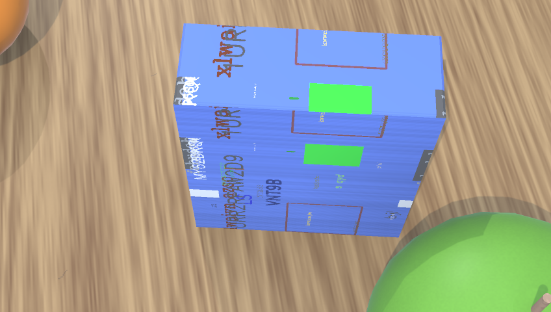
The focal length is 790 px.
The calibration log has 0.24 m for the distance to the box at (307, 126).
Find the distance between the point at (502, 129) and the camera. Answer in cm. 33.8
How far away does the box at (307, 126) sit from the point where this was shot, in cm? 24
